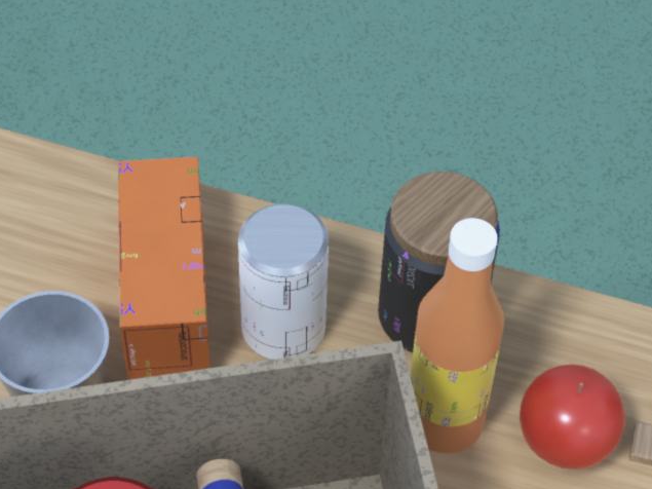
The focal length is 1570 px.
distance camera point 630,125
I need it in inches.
96.6

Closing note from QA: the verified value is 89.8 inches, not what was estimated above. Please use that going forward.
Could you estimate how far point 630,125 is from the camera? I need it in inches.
89.8

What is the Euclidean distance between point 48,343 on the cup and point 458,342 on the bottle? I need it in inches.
12

